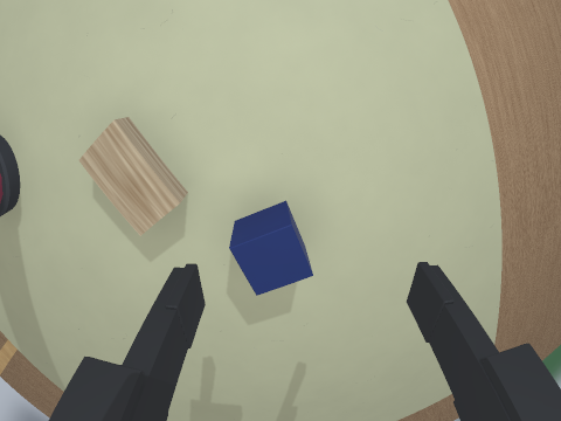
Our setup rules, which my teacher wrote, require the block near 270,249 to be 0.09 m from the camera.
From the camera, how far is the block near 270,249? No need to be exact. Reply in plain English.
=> The block near 270,249 is at a depth of 0.19 m.
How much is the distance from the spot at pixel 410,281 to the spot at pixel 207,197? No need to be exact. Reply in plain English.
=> A string stretched from the spot at pixel 410,281 to the spot at pixel 207,197 would measure 0.22 m.
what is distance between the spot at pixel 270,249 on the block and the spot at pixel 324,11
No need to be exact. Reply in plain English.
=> Between the spot at pixel 270,249 on the block and the spot at pixel 324,11, the distance is 0.18 m.
